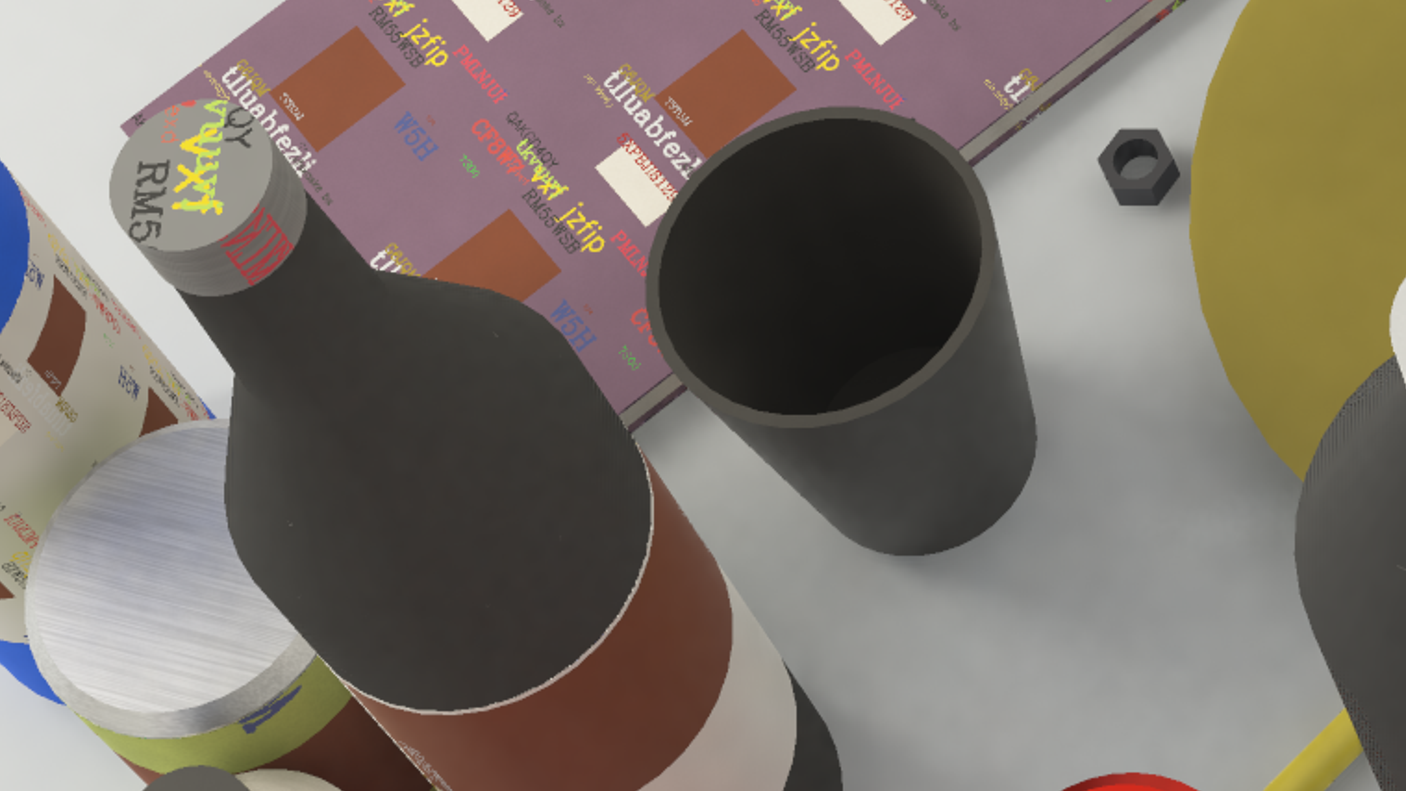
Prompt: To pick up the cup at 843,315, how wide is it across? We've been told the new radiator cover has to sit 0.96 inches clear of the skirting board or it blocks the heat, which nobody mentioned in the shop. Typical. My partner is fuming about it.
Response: approx. 2.9 inches

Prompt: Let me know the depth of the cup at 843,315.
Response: approx. 44.2 inches

